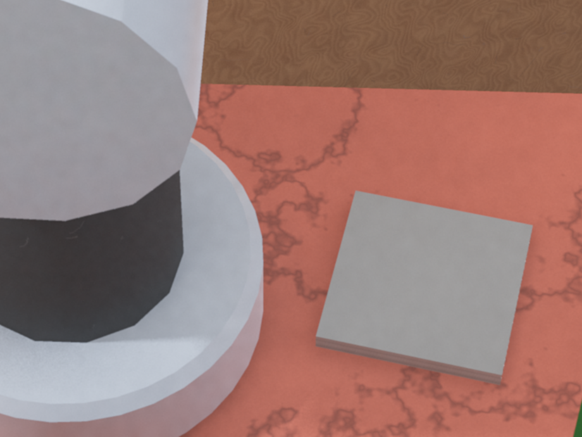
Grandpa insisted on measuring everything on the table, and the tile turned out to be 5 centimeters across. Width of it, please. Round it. 5 centimeters
